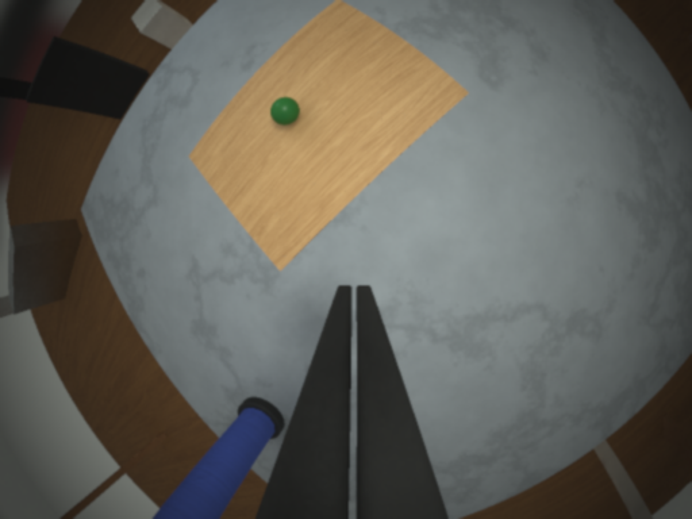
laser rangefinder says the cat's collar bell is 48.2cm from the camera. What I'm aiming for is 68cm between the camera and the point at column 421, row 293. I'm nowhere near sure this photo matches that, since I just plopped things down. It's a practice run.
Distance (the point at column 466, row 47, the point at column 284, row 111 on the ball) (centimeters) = 26.5
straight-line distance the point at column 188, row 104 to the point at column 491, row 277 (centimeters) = 55.1
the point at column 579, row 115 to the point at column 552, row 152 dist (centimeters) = 8.3
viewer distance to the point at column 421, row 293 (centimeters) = 35.2
